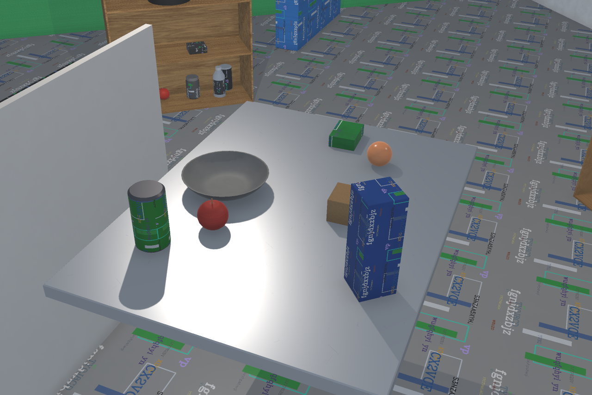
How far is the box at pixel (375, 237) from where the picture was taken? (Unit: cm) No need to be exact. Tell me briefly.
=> That's 102 centimeters.
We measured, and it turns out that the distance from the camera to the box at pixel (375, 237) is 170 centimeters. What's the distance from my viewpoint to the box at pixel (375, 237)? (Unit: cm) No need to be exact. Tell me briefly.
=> That's 170 centimeters.
